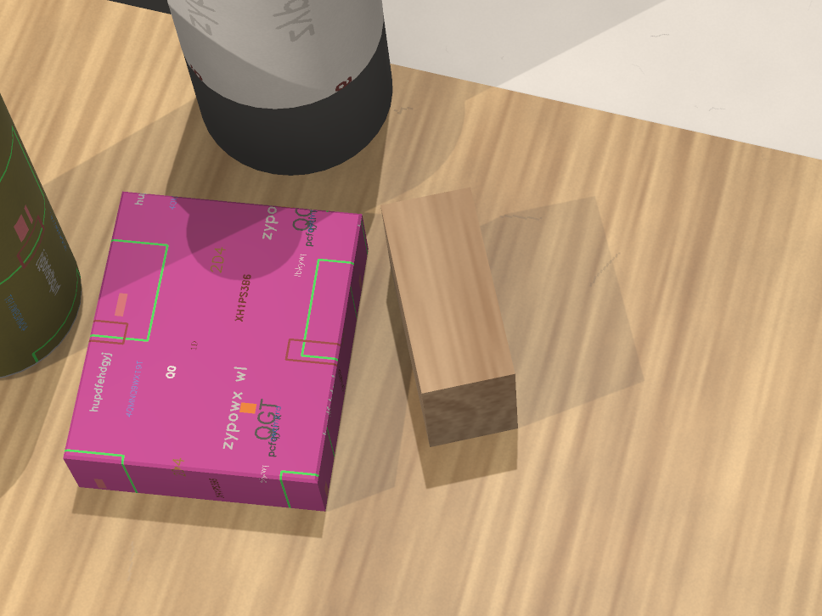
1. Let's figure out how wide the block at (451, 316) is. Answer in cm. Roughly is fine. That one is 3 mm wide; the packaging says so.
It looks closer to 3 cm, so I'd double-check that 3 mm.
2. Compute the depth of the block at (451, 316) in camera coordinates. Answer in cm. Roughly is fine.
60 cm.
